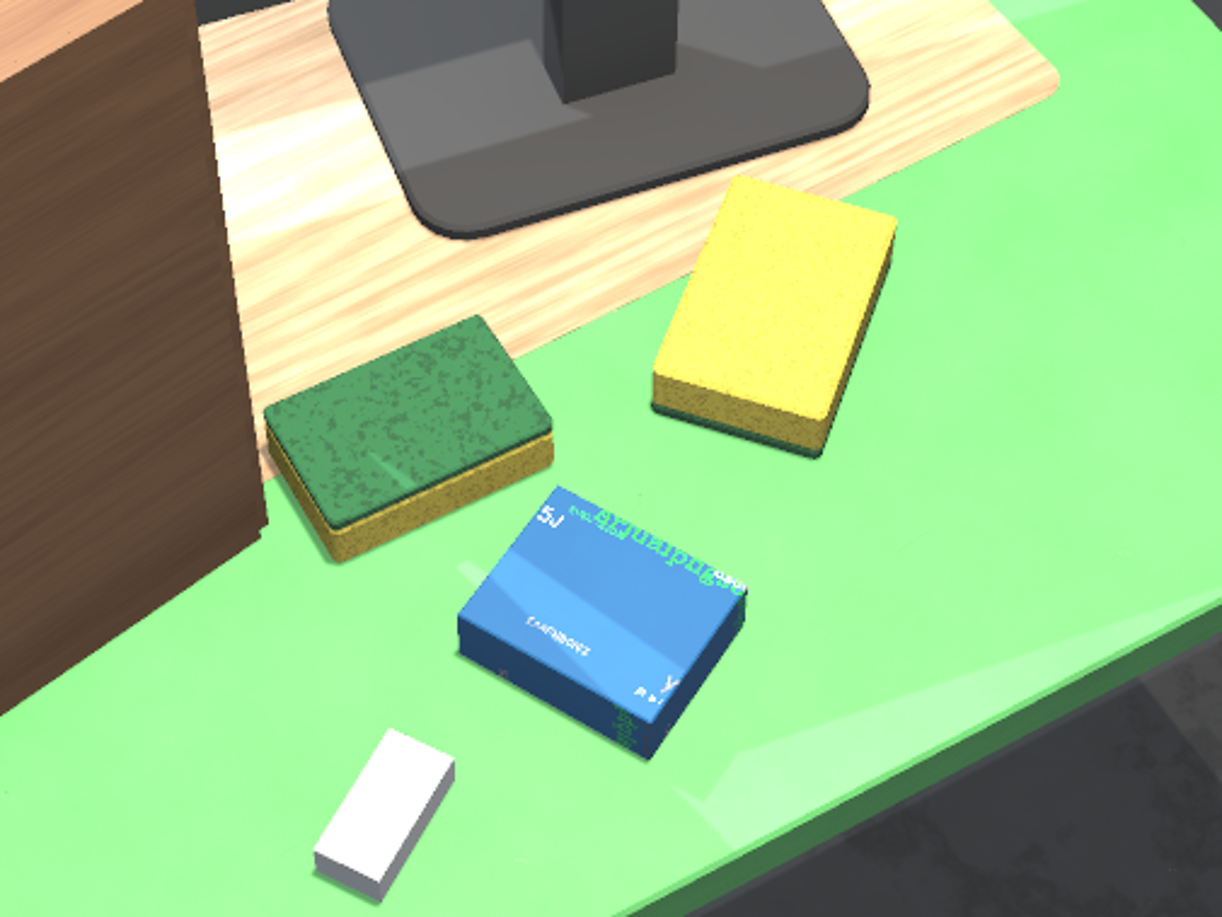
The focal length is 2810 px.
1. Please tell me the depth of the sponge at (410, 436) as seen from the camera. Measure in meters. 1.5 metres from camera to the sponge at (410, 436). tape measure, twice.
1.5 metres
